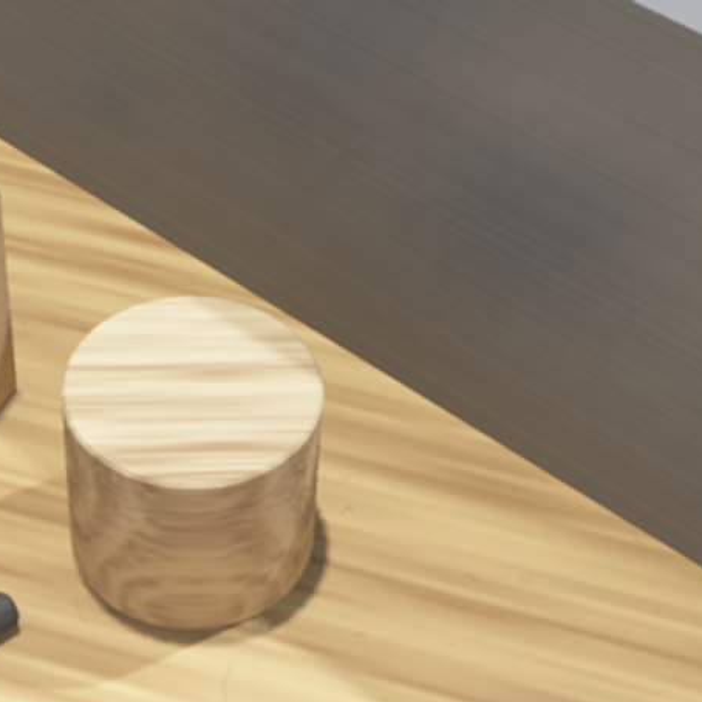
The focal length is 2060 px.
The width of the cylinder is 0.05m.
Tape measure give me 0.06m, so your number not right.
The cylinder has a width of 0.06m.
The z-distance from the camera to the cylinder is 0.47m.
